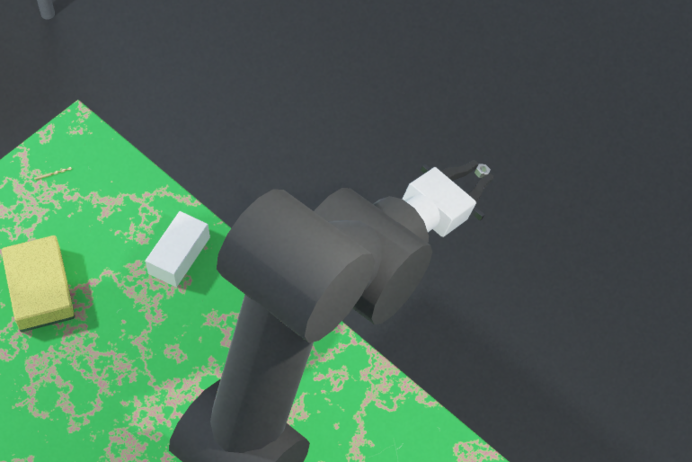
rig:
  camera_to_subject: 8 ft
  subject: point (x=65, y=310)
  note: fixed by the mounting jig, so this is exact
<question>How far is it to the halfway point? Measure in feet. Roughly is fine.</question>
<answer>4 ft</answer>
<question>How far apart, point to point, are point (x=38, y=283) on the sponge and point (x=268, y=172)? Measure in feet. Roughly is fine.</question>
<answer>4 ft</answer>
